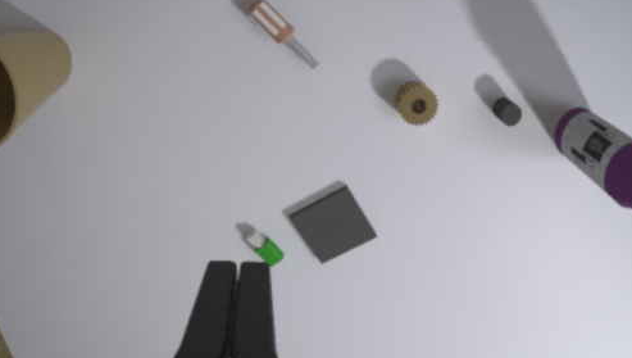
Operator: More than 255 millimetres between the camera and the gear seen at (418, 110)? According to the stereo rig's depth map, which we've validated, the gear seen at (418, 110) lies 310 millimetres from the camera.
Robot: yes
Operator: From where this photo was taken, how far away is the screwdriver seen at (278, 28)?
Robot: 277 millimetres
